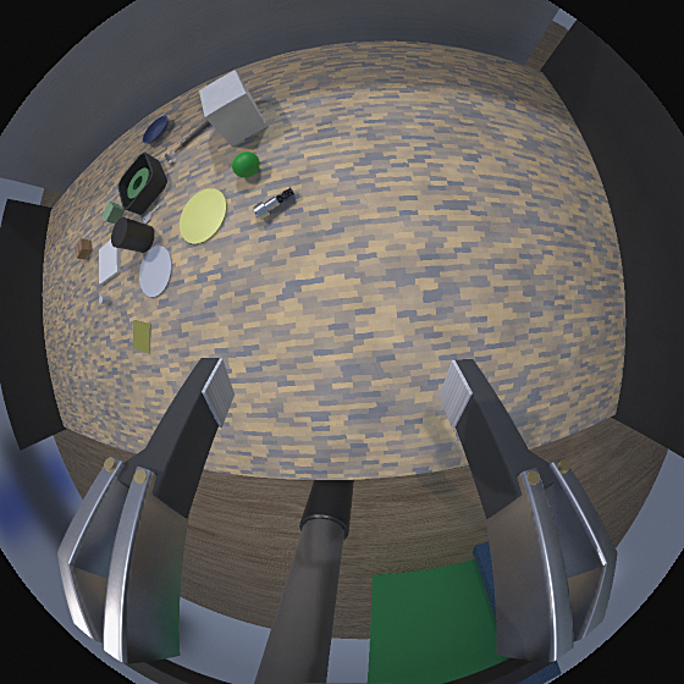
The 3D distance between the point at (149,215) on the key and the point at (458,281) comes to 547 mm.
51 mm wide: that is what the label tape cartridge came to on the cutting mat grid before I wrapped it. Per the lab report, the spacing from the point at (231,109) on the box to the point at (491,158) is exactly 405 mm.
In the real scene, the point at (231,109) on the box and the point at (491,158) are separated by 405 mm, point to point.
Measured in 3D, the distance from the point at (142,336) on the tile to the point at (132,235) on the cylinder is 187 mm.
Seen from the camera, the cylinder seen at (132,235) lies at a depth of 284 mm.
